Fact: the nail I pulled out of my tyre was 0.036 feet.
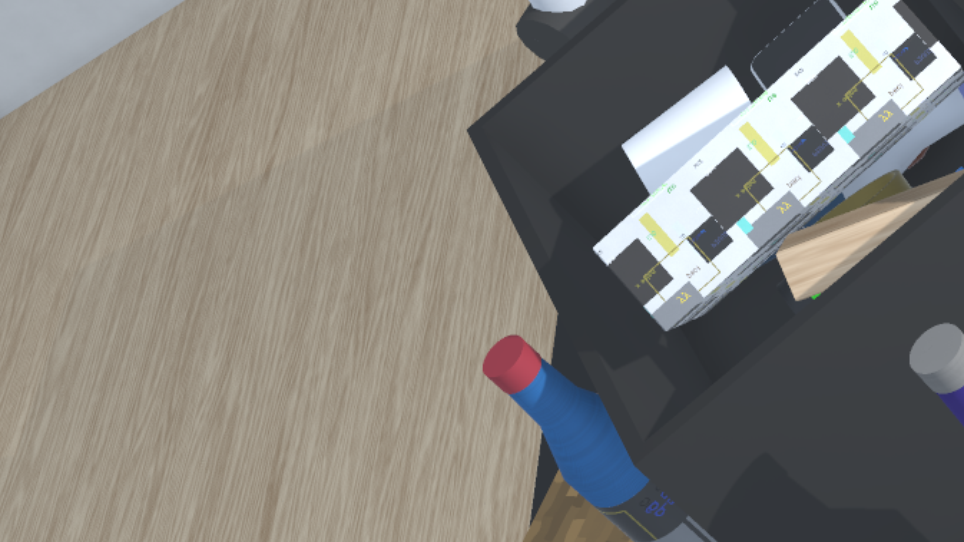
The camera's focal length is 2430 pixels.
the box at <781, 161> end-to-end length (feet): 0.7
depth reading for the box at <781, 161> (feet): 4.3
